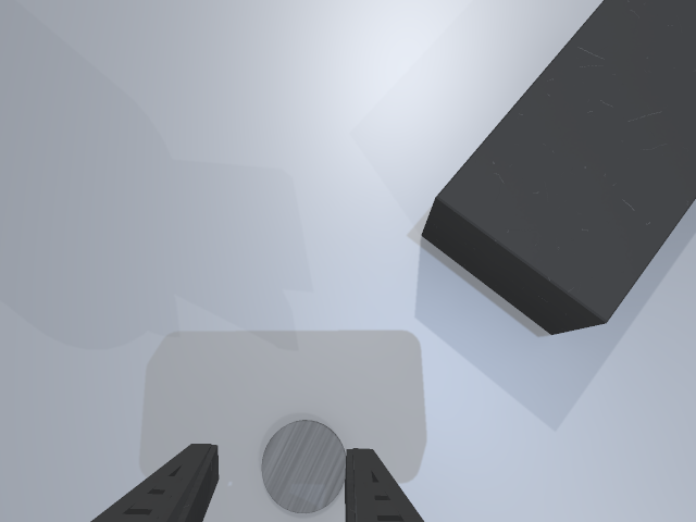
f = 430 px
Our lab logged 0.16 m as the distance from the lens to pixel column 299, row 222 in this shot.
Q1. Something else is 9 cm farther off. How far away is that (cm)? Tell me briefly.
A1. That would be 25 cm.

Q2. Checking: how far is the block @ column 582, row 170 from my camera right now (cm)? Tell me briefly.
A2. The camera is 12.2 cm from the block @ column 582, row 170.

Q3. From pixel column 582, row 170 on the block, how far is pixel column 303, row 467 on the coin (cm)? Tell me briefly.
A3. I get 12.1 cm.

